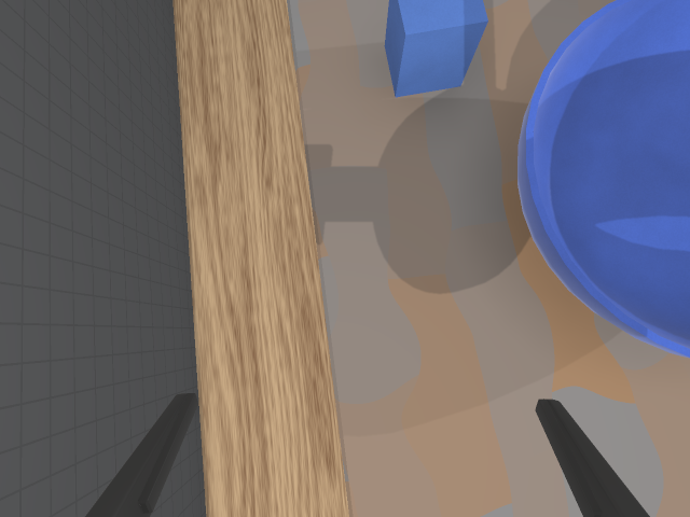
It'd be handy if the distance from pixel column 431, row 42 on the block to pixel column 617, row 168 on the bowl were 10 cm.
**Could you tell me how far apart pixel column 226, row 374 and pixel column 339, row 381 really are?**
75 cm.

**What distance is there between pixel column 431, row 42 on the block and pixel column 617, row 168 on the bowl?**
12 cm.

